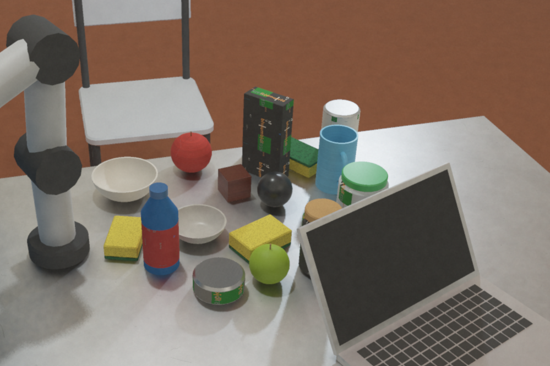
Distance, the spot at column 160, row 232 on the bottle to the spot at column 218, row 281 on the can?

0.4 ft

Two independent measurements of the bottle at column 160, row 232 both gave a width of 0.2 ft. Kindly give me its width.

0.2 ft

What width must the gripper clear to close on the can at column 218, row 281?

0.3 ft

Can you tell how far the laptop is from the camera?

4 ft

